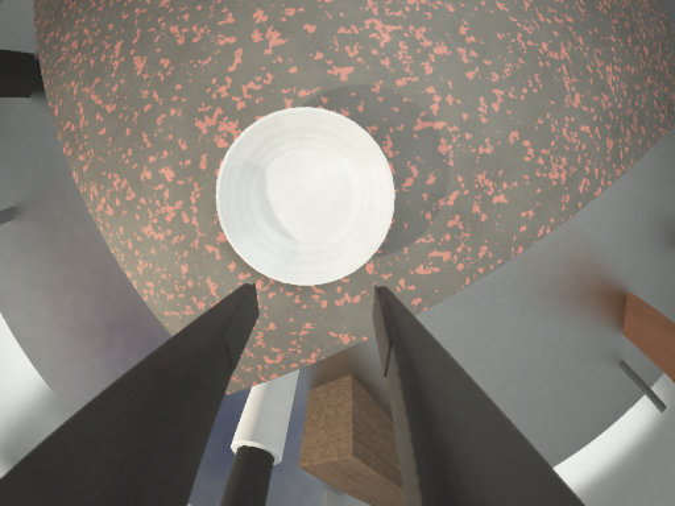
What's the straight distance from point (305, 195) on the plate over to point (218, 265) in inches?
4.6 in
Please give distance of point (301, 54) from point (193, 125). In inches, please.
4.8 in
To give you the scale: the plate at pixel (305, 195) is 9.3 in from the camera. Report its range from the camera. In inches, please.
9.3 in
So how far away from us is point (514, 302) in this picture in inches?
44.8 in
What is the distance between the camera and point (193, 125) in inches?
8.6 in
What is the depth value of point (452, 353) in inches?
48.9 in
